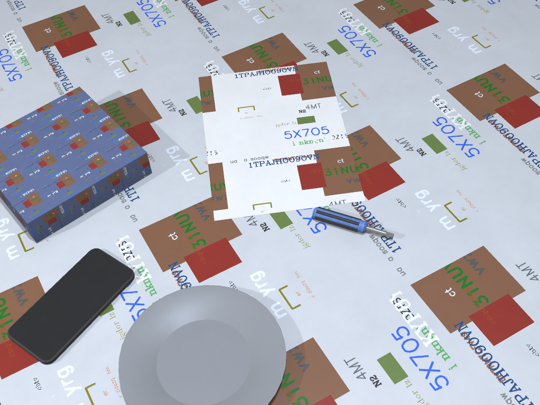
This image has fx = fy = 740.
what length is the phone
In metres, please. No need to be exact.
Roughly 0.16 m.
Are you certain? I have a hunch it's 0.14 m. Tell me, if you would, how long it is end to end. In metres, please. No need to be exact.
Roughly 0.16 m.
